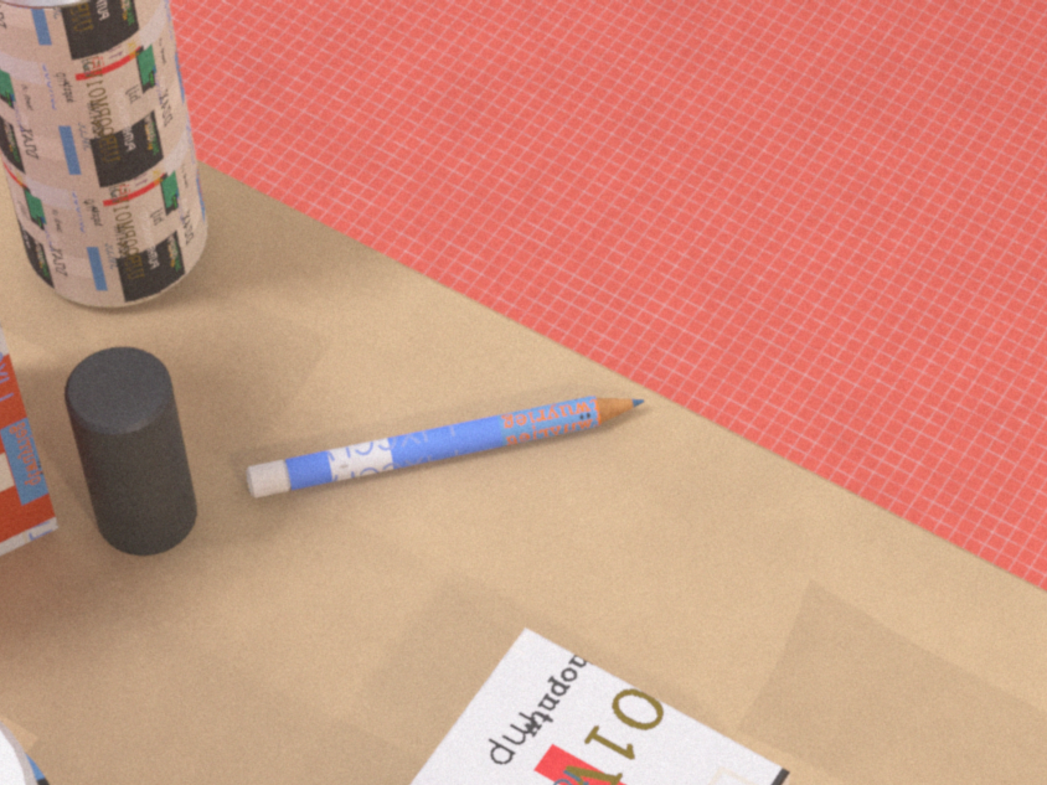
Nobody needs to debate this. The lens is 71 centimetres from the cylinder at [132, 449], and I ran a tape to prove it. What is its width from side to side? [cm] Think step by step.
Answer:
Distance = 71.0 cm, as given
Edges: (82, 463), (182, 438)
Span in pixels = √((182 − 82)² + (463 − 438)²) = 103 px
Focal length ≈ 2890 px
Physical span = distance × span in pixels ÷ focal length = 71.0 × 103 ÷ 2890 = 2.5 cm
